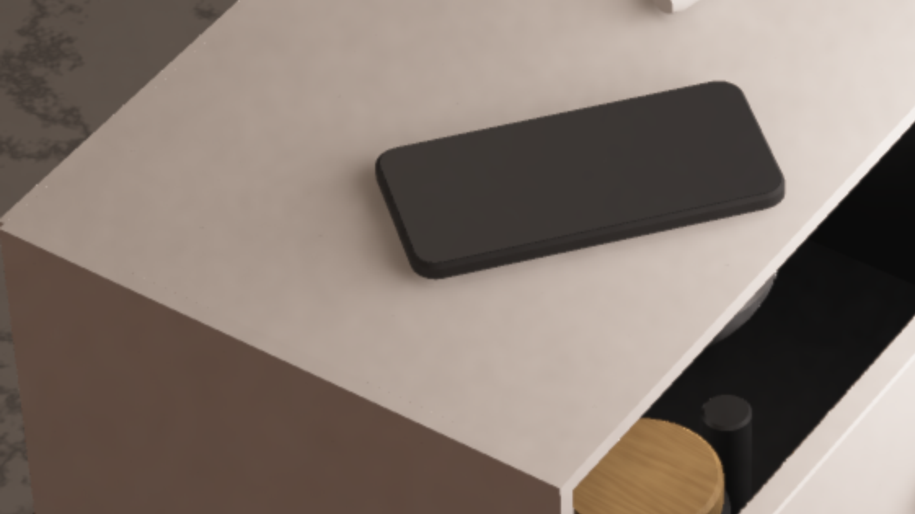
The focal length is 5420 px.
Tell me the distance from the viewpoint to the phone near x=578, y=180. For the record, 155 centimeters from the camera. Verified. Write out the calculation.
Depth = 155.0 cm (as stated)
So the depth is 155.0 cm.
